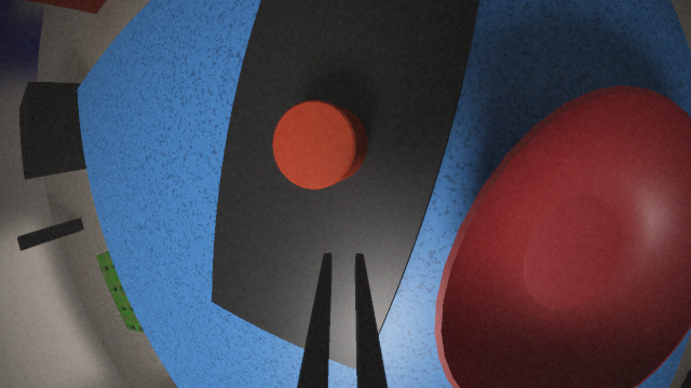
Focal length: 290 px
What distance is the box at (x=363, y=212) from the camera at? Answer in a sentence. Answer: Relative to the camera, the box at (x=363, y=212) sits at a depth of 14.3 centimeters.
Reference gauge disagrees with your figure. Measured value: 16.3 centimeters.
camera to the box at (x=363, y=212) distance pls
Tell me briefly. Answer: The scene depth at the box at (x=363, y=212) is 16.3 centimeters.
